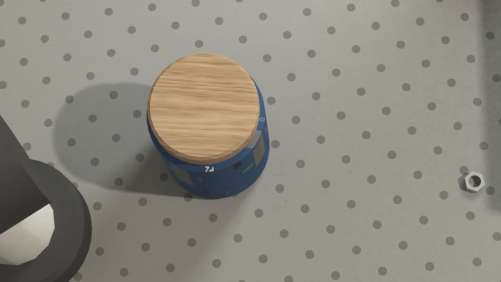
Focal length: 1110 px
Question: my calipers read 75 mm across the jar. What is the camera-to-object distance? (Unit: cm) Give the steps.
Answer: Actual span = 7.5 cm (given)
Edges: (151, 137), (265, 114)
Apparent span = √((265 - 151)² + (137 - 114)²) = 116 px
Distance = focal length · actual span / apparent span = 1110 · 7.5 / 116 = 71.8 cm
